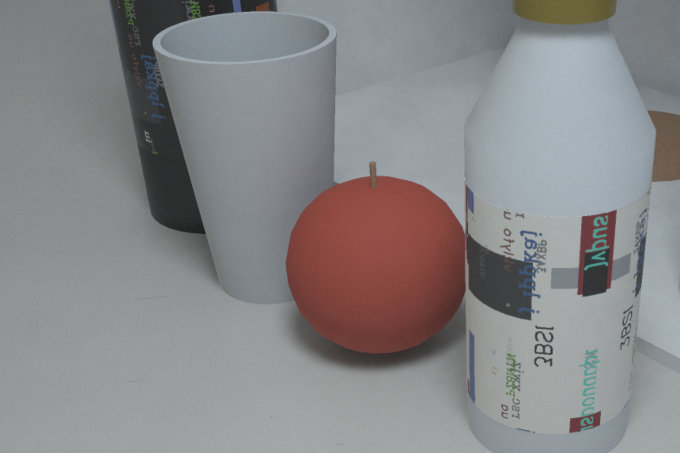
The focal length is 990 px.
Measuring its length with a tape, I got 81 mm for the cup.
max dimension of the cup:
81 mm
